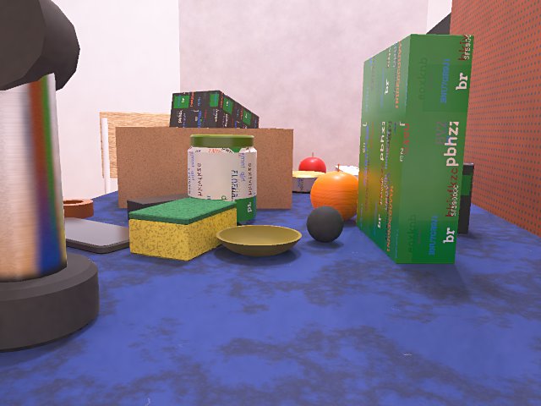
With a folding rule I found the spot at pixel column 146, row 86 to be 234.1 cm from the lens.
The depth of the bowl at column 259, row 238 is 34.5 cm.
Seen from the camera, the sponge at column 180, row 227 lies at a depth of 29.3 cm.
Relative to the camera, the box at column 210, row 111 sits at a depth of 55.1 cm.
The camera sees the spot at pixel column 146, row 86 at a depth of 234.1 cm.
